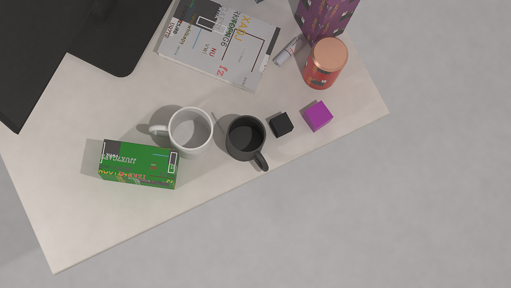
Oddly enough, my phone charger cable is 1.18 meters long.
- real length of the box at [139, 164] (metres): 0.13
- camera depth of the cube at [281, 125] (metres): 1.31
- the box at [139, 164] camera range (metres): 1.23
